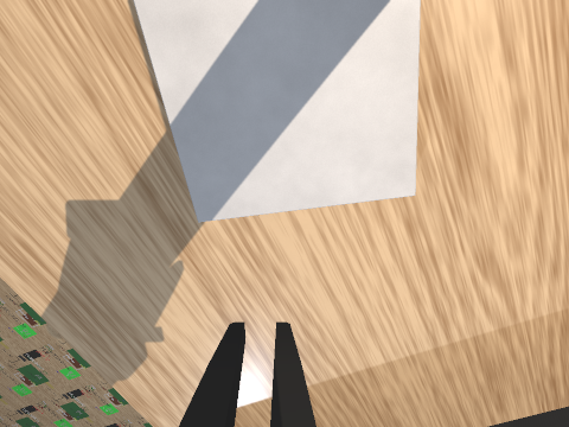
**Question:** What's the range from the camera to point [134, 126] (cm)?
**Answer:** 28.2 cm

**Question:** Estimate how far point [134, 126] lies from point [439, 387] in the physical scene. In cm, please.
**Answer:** 43.2 cm

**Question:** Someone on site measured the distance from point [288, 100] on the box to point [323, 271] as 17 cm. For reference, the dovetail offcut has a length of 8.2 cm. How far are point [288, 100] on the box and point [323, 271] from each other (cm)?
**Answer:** 17 cm

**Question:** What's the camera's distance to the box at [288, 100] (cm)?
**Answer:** 25.4 cm

